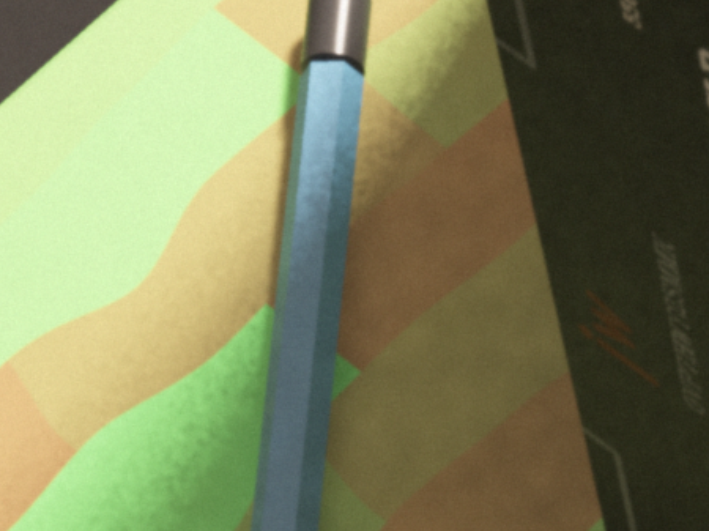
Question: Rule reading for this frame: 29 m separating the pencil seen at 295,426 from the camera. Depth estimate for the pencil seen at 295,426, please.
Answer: About 29 inches, going by the photo. Is 29 m a typo?

